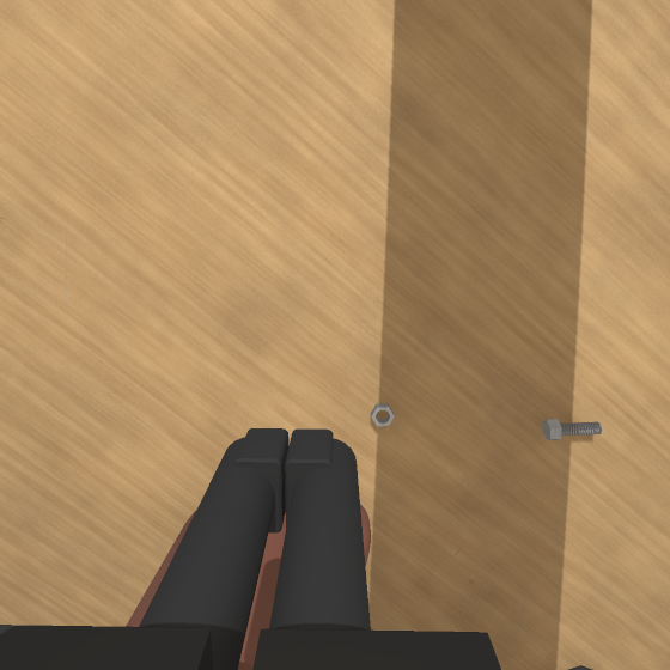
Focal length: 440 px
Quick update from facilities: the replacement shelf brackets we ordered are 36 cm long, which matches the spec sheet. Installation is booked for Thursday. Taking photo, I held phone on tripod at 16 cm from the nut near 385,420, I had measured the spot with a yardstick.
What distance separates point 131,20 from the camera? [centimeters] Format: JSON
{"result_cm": 13.9}
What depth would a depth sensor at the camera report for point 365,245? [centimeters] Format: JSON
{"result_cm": 15}
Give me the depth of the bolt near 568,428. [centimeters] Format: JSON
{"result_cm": 15.6}
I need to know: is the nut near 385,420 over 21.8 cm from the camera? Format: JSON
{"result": false}
